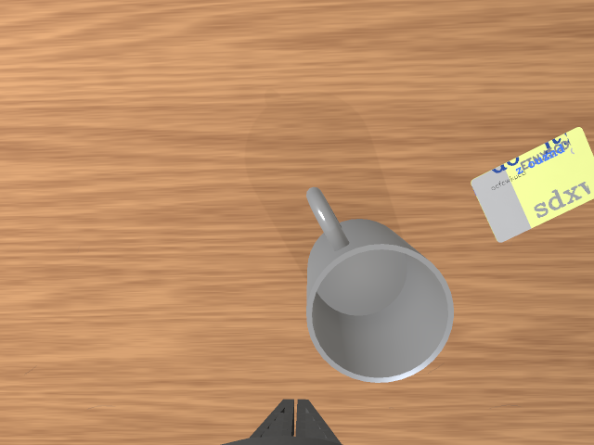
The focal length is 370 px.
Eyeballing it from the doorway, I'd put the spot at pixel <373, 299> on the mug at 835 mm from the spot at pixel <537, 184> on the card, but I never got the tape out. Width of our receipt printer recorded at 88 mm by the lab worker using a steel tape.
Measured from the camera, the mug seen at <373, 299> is 292 mm away.
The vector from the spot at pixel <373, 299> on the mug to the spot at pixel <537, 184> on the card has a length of 149 mm.
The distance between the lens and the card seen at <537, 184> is 278 mm.
